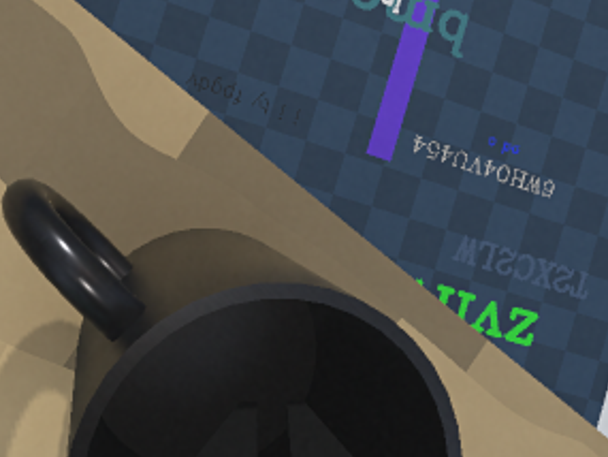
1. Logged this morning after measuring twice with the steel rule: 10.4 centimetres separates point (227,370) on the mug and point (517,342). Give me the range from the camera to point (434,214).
around 25 centimetres
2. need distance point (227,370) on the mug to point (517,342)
10.4 centimetres
